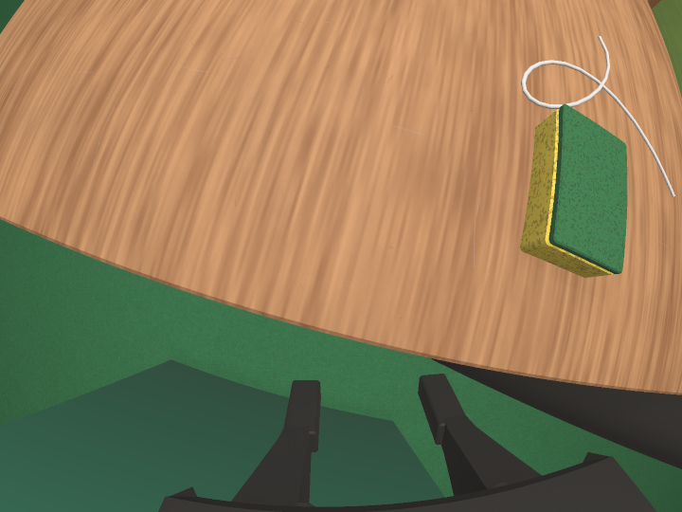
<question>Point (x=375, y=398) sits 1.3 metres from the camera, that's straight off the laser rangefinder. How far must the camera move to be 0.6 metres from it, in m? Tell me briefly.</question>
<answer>That comes to 0.7 metres.</answer>
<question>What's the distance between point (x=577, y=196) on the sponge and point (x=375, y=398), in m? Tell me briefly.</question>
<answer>I get 1.269 metres.</answer>
